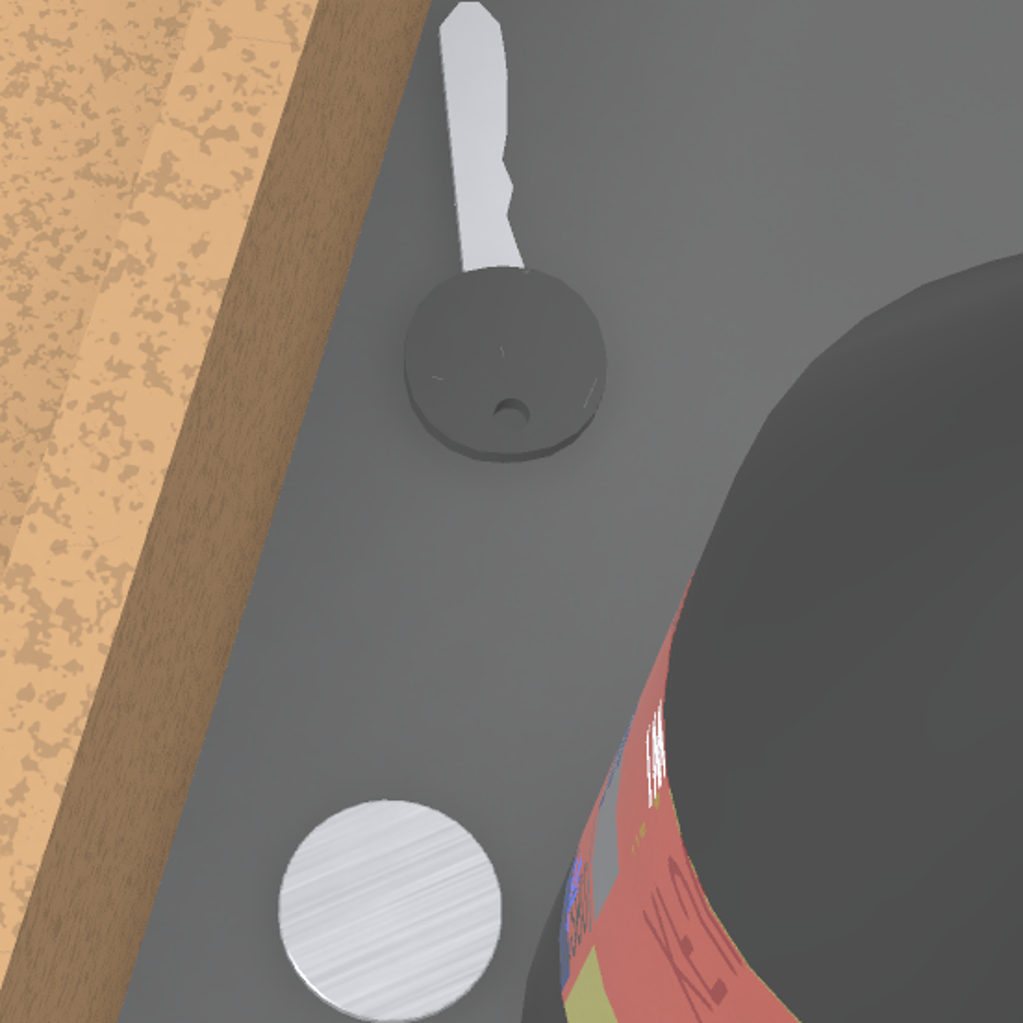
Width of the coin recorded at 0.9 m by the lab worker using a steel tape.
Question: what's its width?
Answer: It looks closer to 0.9 inches, so I'd double-check that 0.9 m.

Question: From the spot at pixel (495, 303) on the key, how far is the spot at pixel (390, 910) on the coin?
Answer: 2.8 inches

